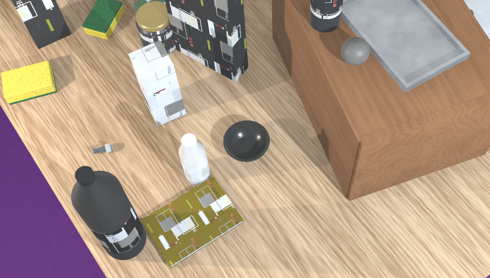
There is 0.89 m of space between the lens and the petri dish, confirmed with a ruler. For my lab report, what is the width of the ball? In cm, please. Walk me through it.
Depth ~ 115.2 cm
Edge pixels: (341, 51), (369, 51)
Span in pixels = 369 - 341 = 28 px
Focal length ~ 640 px
Actual span = depth * span in pixels / focal length = 115.2 * 28 / 640 = 5.0 cm
